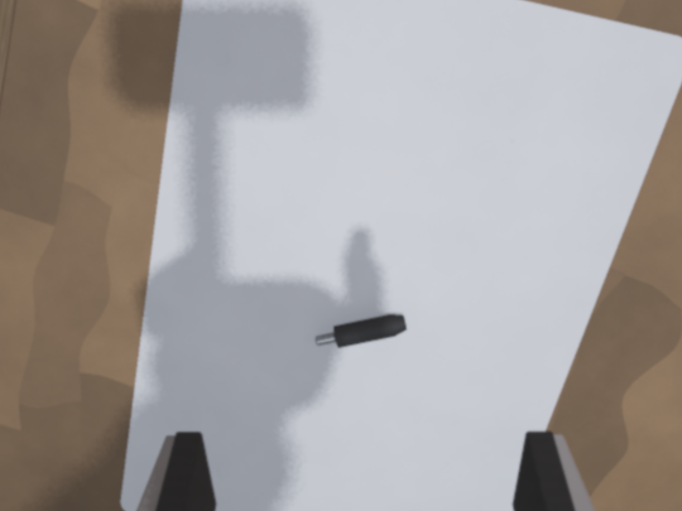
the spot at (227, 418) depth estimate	40.2 centimeters
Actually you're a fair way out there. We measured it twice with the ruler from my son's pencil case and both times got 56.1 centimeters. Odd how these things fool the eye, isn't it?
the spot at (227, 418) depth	56.1 centimeters
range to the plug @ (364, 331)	51.2 centimeters
